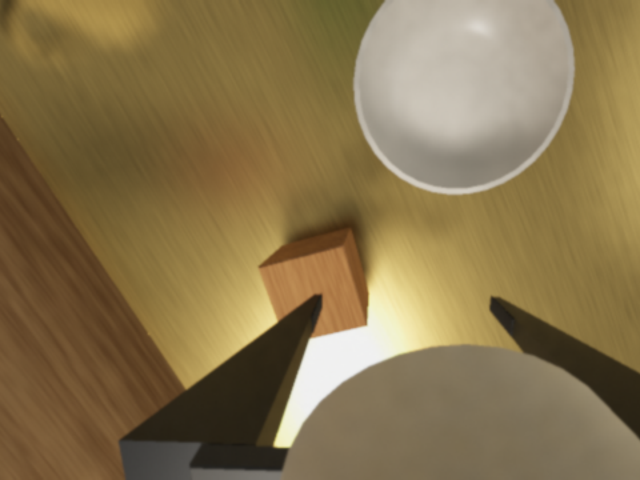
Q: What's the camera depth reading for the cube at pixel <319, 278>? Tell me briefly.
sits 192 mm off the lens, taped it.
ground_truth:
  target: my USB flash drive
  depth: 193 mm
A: According to the information above, 192 mm.
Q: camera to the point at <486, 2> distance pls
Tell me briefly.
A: The camera is 174 mm from the point at <486, 2>.
